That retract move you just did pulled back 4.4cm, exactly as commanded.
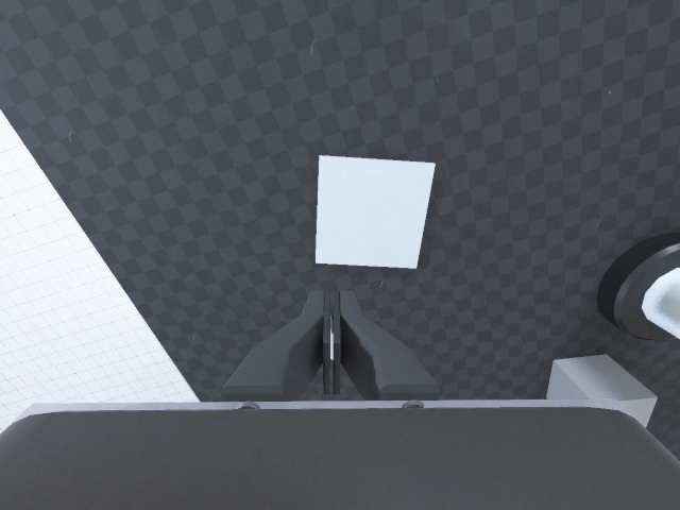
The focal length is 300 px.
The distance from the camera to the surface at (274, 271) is 24.4cm.
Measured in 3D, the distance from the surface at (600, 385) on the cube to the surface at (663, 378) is 10.7cm.
